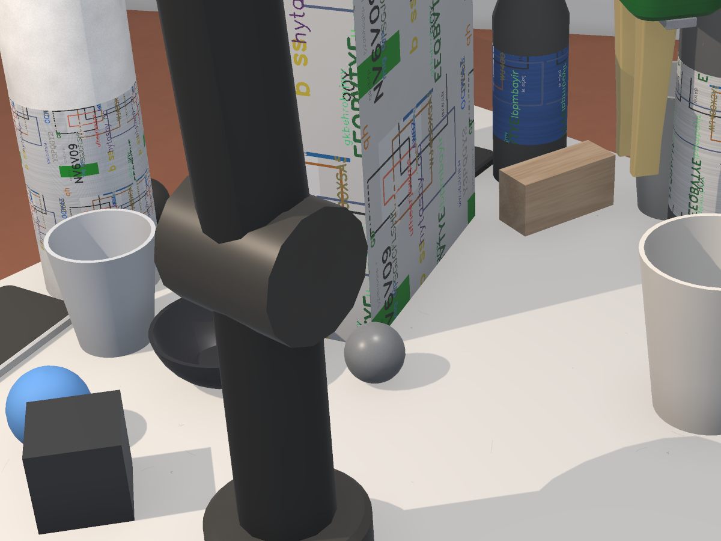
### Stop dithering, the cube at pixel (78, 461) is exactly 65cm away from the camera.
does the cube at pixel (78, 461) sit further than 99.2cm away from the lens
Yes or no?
no

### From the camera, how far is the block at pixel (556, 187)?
That's 88.5cm.

